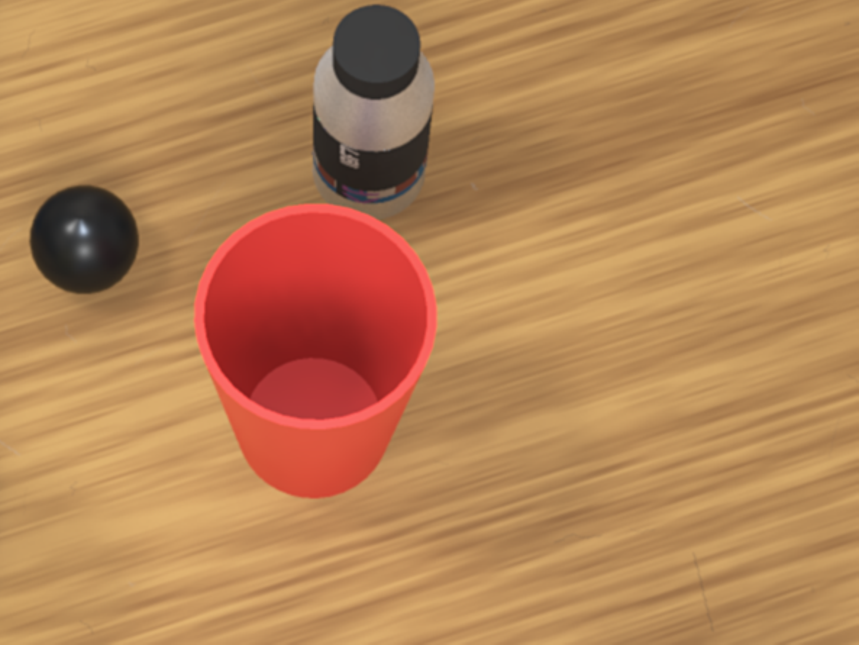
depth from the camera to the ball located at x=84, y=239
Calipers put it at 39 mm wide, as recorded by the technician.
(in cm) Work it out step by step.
Actual span: about 3.9 cm (as stated)
Edge pixels: (29, 239), (138, 239)
Span in the image = 138 - 29 = 109 px
Focal length: about 2720 px
Distance from the camera = focal length * actual span / span in the image = 2720 * 3.9 / 109 = 97.3 cm
